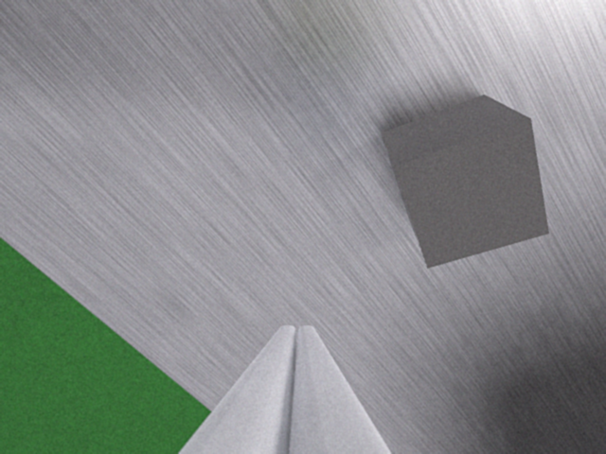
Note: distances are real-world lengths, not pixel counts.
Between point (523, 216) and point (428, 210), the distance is 3.2 cm.
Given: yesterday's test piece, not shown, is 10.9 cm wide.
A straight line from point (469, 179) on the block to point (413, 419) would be 18.2 cm long.
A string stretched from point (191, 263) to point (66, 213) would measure 6.5 cm.
